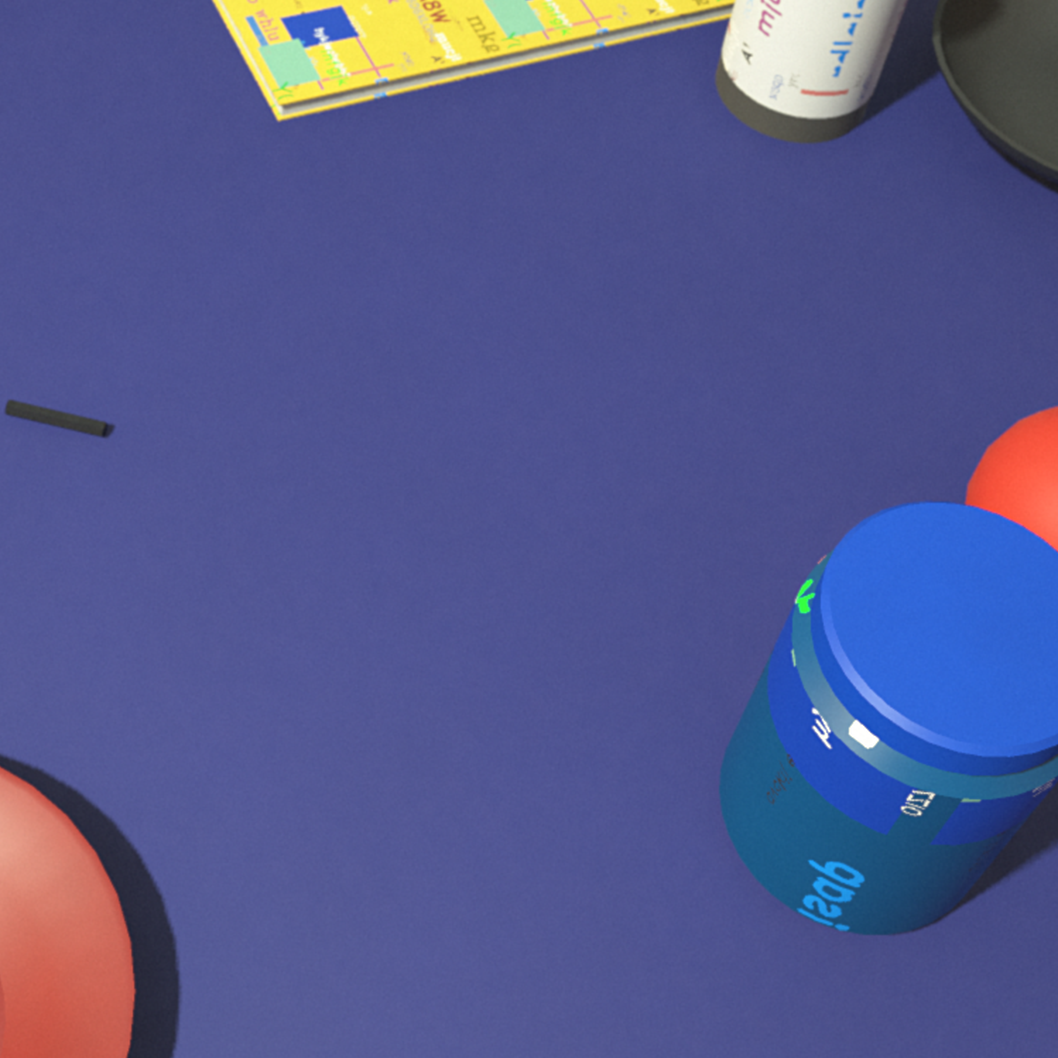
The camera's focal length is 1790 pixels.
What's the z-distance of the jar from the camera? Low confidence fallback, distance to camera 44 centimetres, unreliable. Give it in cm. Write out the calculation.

Actual size ≈ 8.5 cm
Edge pixels: (787, 619), (1029, 816)
Apparent size = √((1029 − 787)² + (816 − 619)²) = 312 px
Depth = focal length × actual size / apparent size = 1790 × 8.5 / 312 = 48.8 cm
